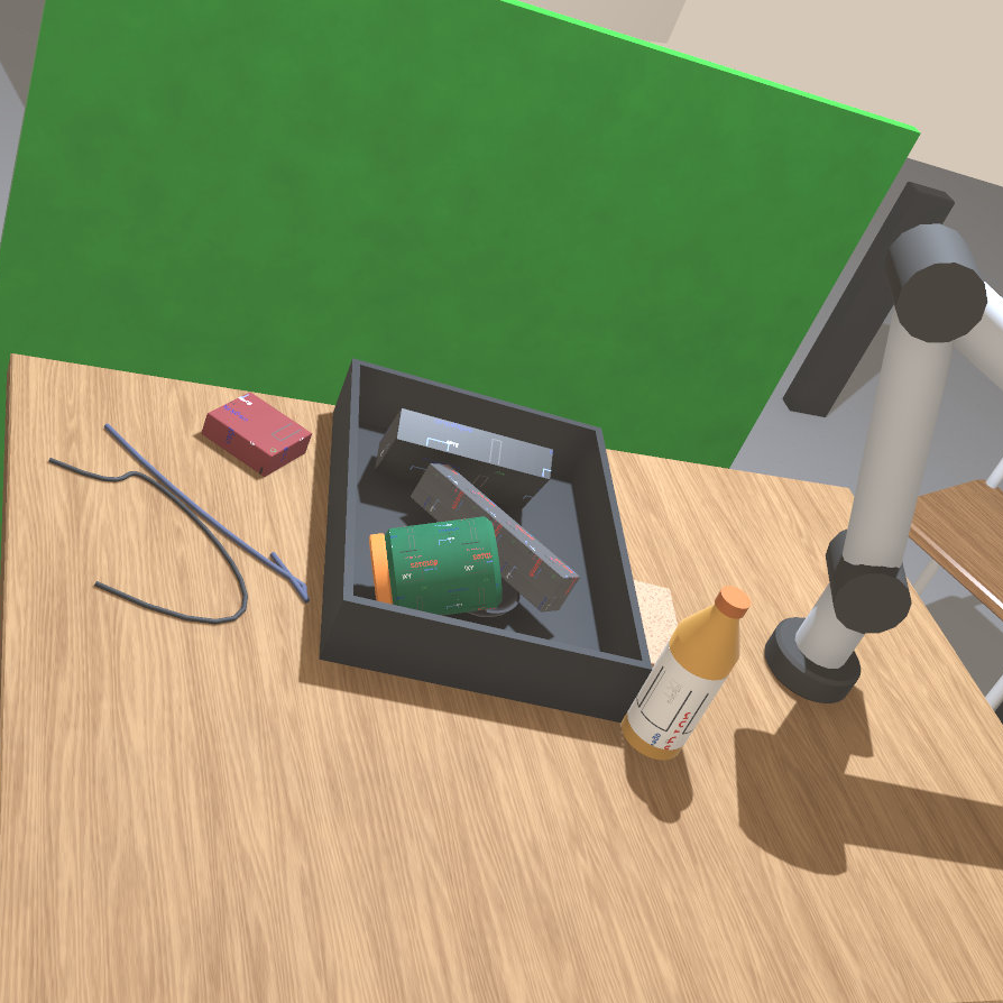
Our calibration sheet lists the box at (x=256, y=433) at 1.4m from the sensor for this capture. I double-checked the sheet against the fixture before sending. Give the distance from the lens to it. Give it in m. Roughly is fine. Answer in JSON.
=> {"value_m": 1.4}
